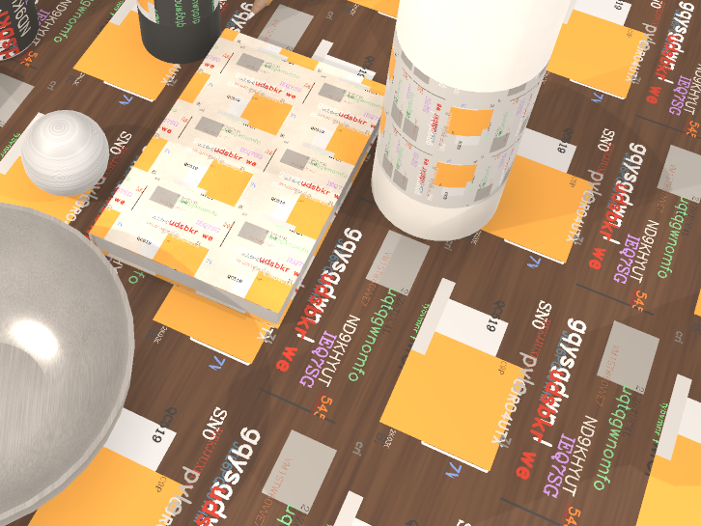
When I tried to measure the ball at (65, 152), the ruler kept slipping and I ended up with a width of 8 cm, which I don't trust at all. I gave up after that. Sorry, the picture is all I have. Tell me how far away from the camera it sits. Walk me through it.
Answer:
True span ≈ 5.5 cm
Endpoints: (21, 152), (108, 152)
Span in the image = 108 − 21 = 87 px
Focal length ≈ 1030 px
Depth = focal length × true span ÷ span in the image = 1030 × 5.5 ÷ 87 = 65.1 cm
